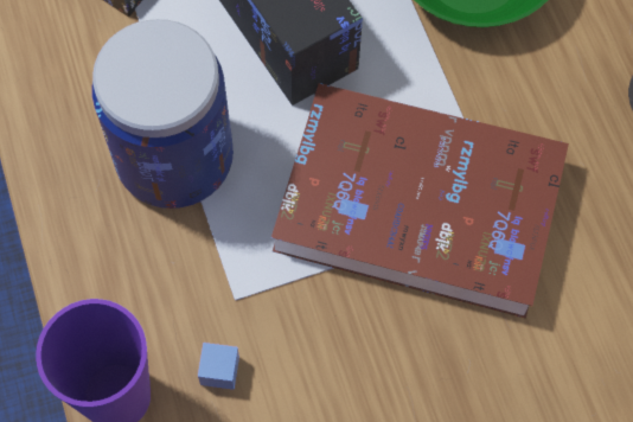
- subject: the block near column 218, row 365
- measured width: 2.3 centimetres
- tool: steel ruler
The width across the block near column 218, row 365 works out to 2.3 centimetres.
